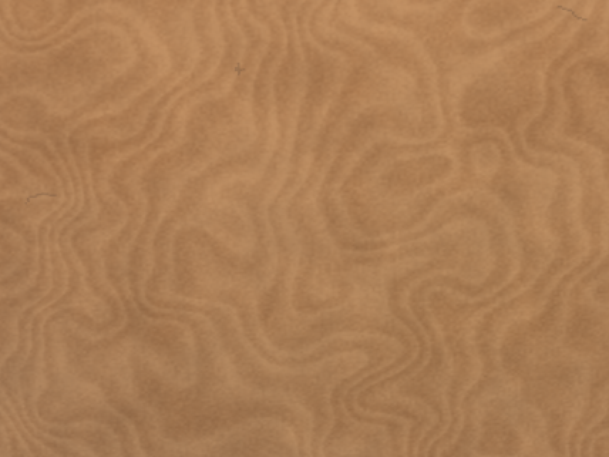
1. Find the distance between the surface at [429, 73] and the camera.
69.4 cm.
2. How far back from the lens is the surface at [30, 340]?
71.9 cm.
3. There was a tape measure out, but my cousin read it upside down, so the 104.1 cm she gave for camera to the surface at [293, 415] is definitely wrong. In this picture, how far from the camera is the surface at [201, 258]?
71.2 cm.
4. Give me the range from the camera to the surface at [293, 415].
73.2 cm.
